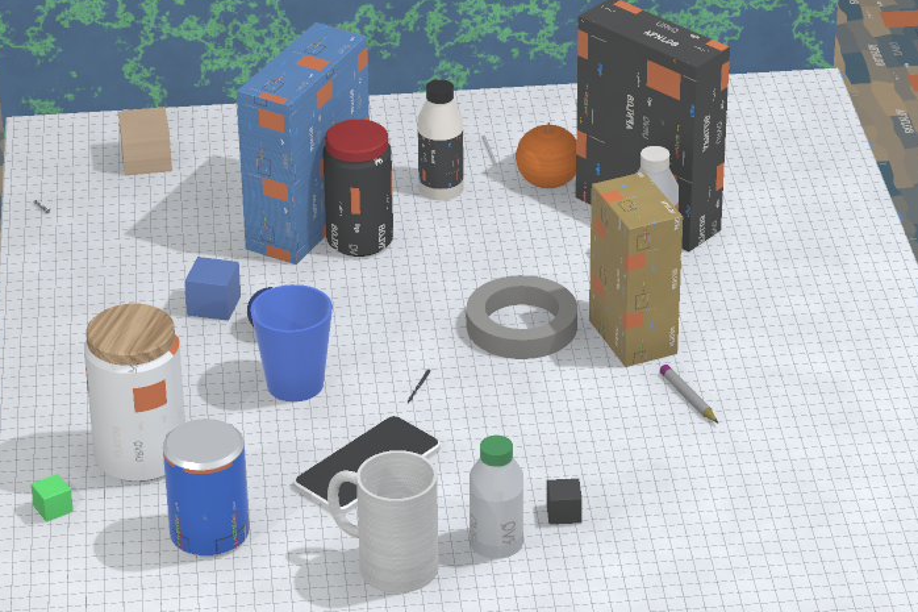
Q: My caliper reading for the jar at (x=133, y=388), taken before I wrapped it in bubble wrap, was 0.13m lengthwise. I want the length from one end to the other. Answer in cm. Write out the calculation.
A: Real size ≈ 13.0 cm (from the question)
There's nothing to calculate: the length is 13.0 cm.
